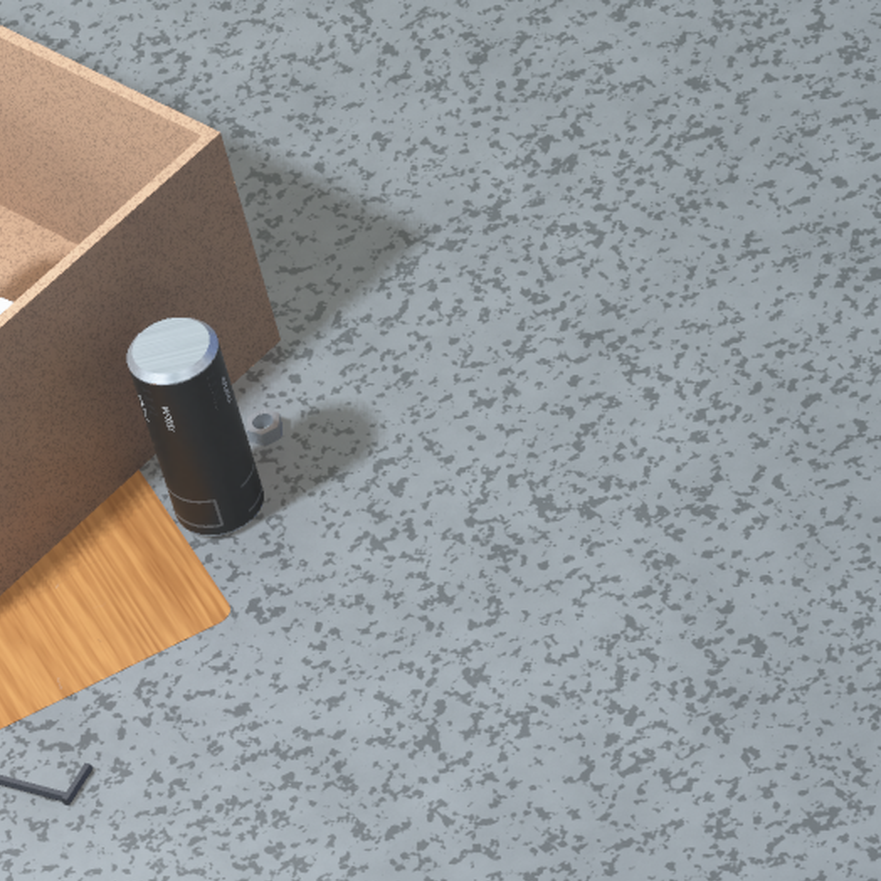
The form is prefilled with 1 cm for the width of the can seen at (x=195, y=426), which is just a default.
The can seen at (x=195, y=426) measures 5 cm across.
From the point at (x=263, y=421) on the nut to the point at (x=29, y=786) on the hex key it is 30 cm.
